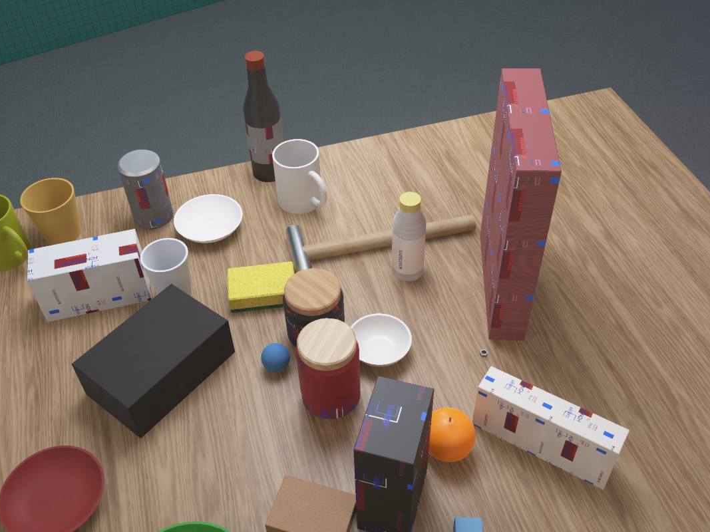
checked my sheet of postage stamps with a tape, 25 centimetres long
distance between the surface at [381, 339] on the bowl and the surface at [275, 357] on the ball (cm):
16
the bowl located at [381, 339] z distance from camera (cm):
109
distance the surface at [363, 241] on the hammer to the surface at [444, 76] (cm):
195
